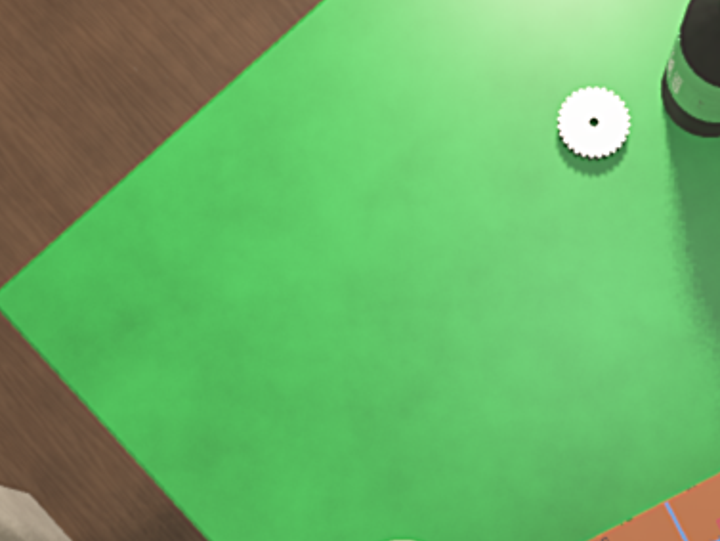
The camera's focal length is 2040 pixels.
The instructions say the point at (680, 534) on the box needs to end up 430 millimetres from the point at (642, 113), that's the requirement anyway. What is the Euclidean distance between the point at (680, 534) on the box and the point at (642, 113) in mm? 272
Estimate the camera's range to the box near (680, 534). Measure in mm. 1098
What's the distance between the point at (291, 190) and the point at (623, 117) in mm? 205
